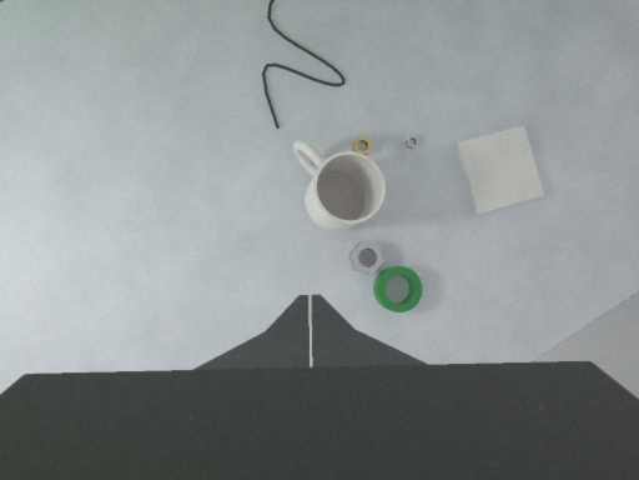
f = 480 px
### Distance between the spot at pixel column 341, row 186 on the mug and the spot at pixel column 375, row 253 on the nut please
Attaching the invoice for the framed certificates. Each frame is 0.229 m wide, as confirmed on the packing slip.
approximately 0.082 m

